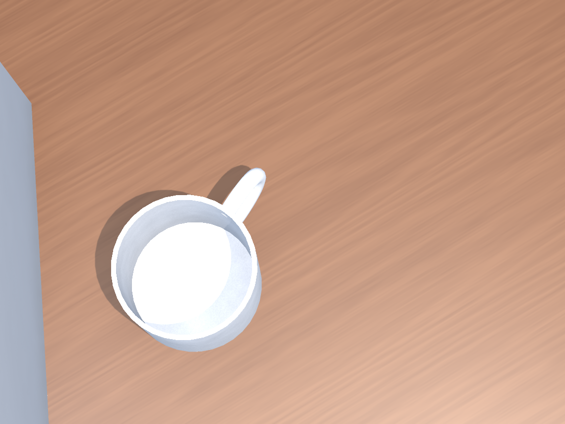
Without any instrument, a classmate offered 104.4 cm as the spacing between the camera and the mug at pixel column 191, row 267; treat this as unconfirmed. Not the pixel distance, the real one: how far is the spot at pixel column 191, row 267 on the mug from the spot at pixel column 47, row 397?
Straight line: 12.5 cm.
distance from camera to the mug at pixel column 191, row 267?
89.8 cm or so.
